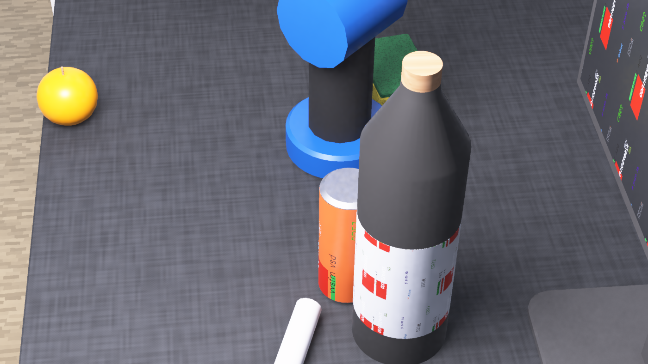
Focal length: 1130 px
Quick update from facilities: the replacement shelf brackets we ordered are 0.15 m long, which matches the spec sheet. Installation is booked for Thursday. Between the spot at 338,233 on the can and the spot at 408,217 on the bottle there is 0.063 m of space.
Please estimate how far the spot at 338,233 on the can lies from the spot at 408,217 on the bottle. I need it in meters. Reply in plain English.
The vector from the spot at 338,233 on the can to the spot at 408,217 on the bottle has a length of 0.063 m.
